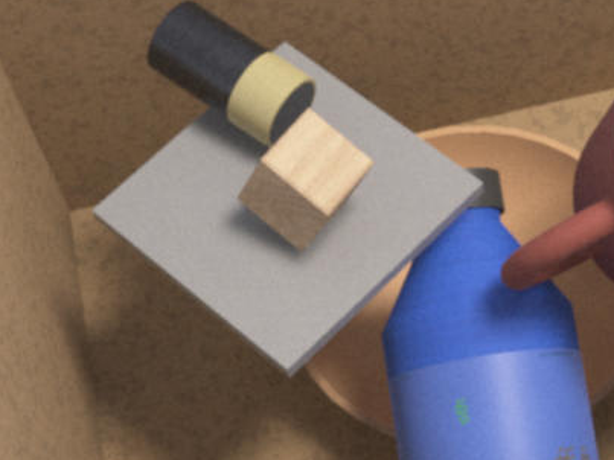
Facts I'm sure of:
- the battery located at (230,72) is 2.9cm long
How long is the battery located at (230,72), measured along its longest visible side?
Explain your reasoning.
Physical size ~ 2.9 cm (given)
Answer: 2.9 cm
